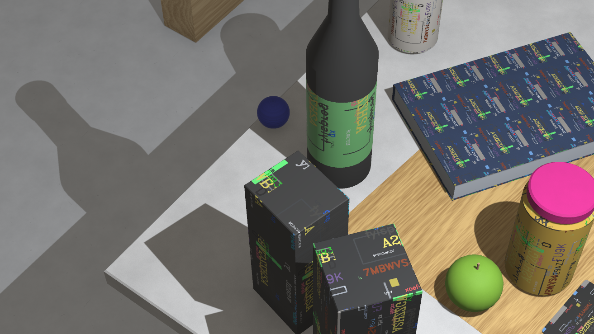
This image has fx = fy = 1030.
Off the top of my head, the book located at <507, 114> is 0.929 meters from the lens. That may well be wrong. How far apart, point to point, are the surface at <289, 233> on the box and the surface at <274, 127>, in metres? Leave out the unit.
0.32
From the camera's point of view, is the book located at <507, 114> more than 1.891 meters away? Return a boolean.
false
